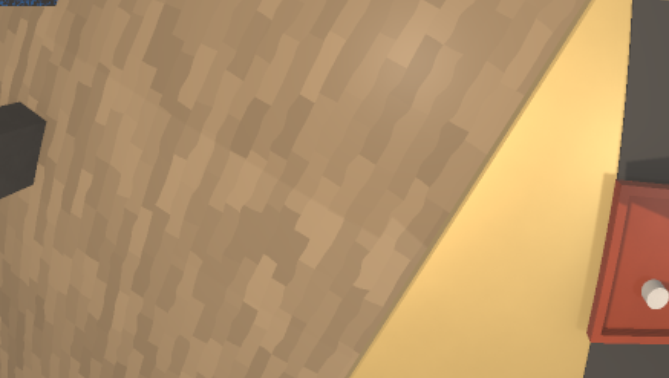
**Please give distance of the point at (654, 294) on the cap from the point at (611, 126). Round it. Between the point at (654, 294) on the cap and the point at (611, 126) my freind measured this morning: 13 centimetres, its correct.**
13 centimetres

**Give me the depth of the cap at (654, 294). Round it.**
about 31 centimetres

